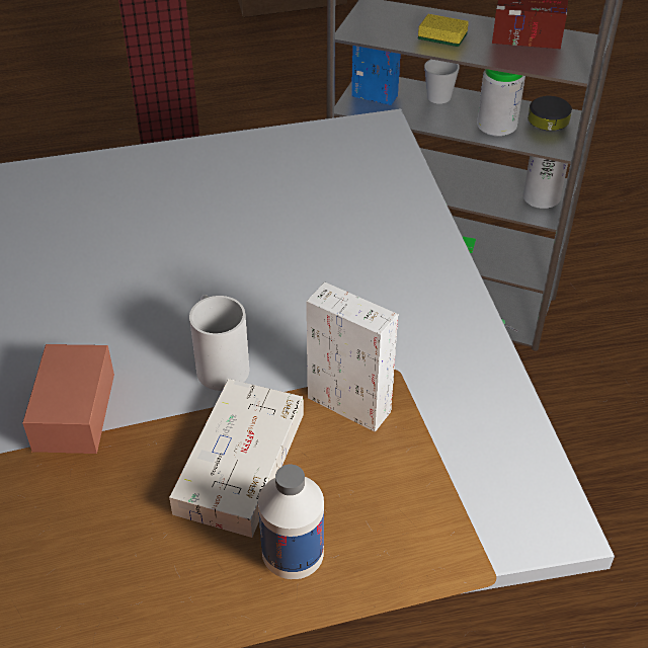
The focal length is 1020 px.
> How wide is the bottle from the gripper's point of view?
Probably around 6.6 centimeters.
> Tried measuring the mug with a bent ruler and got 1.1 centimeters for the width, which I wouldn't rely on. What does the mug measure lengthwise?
It's about 11.8 centimeters long.
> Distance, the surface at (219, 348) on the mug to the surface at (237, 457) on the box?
Approximately 14.4 centimeters.
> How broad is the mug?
It's about 6.6 centimeters across.
